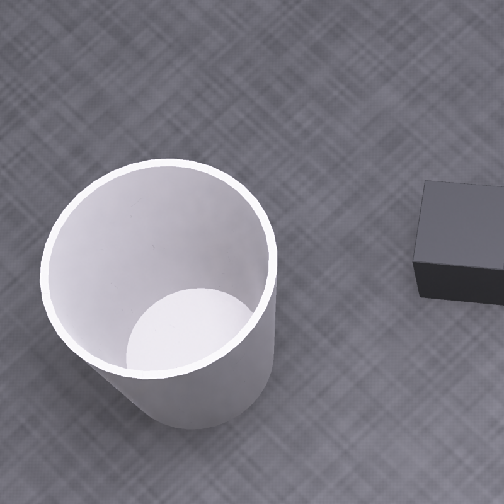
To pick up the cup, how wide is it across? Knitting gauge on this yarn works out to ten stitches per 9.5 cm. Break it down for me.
Distance from the camera ≈ 88.8 cm
Edge pixels: (41, 288), (275, 297)
Span in the image = √((275 − 41)² + (297 − 288)²) = 234 px
Focal length ≈ 2460 px
Physical span = distance from the camera × span in the image / focal length = 88.8 × 234 / 2460 = 8.4 cm
